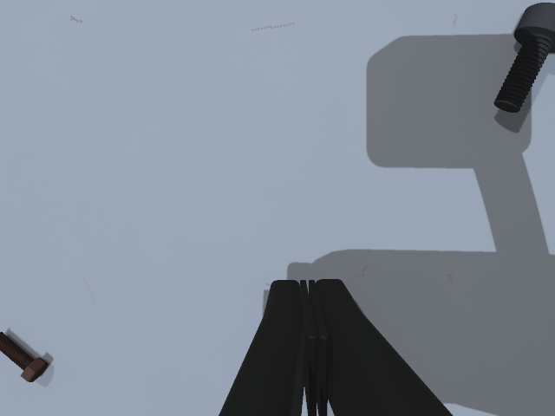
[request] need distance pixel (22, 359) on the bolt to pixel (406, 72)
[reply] 17 cm
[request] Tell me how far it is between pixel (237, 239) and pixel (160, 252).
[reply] 3 cm
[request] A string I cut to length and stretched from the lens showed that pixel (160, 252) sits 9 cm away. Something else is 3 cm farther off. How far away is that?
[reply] 12 cm
